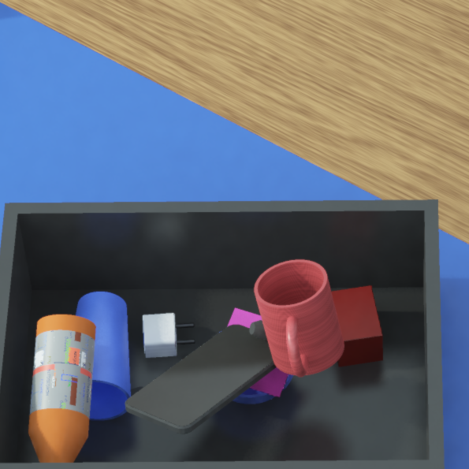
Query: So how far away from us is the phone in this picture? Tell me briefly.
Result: The camera sees the phone at a depth of 2.32 meters.
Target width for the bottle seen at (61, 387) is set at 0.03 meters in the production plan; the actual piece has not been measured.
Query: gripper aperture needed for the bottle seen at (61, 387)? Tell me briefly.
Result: Measured across, the bottle seen at (61, 387) comes to 0.05 meters.
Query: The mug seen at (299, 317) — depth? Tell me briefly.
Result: Measured from the camera, the mug seen at (299, 317) is 2.28 meters away.
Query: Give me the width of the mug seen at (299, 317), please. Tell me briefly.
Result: The span of the mug seen at (299, 317) from edge to edge is 0.06 meters.
